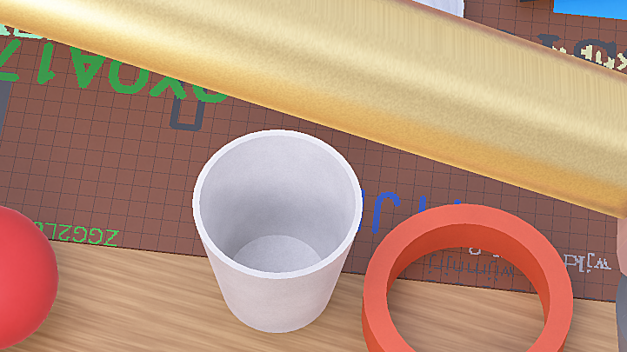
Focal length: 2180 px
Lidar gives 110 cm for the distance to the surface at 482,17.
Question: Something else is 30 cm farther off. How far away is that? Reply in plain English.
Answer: Going by the figure you gave, it's 140 cm.

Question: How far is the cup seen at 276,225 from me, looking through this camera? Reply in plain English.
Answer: 102.7 cm.

